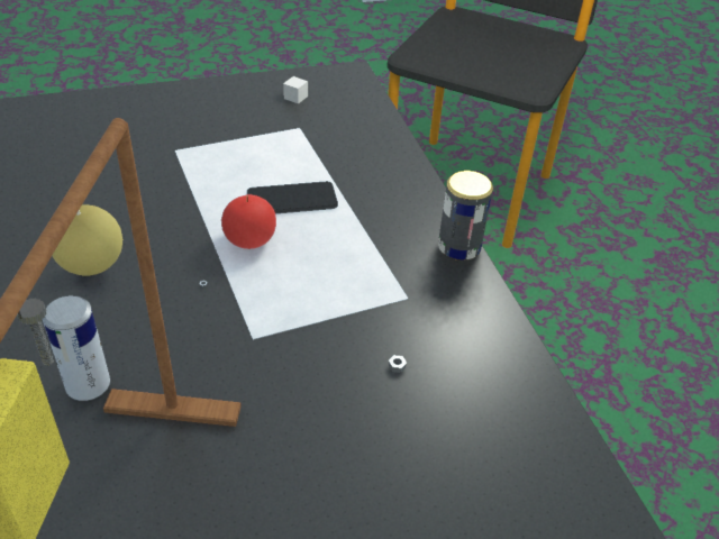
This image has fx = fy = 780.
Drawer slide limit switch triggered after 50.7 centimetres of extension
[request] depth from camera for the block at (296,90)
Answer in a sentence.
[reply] The camera is separated from the block at (296,90) by 147.4 centimetres.
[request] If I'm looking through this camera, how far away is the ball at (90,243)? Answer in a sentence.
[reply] The camera is separated from the ball at (90,243) by 60.4 centimetres.
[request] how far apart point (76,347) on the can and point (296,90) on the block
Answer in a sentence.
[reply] From point (76,347) on the can to point (296,90) on the block it is 75.3 centimetres.
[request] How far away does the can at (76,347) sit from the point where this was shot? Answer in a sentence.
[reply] The can at (76,347) sits 88.7 centimetres from the camera.
